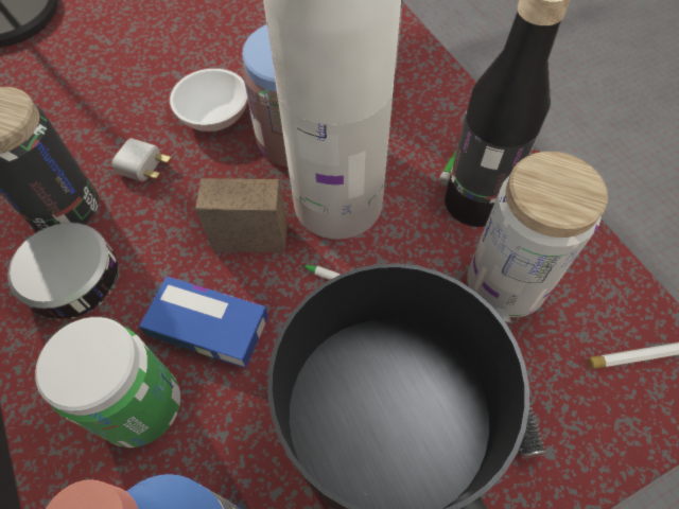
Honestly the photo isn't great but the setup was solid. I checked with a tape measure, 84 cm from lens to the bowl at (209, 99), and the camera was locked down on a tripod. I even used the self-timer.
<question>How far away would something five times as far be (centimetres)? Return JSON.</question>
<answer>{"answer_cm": 420}</answer>
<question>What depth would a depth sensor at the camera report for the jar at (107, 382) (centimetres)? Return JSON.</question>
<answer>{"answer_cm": 47}</answer>
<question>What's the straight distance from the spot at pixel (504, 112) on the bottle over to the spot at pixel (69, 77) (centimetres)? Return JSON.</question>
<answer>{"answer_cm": 70}</answer>
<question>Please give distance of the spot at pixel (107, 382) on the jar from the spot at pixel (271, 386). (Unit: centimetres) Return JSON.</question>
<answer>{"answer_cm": 14}</answer>
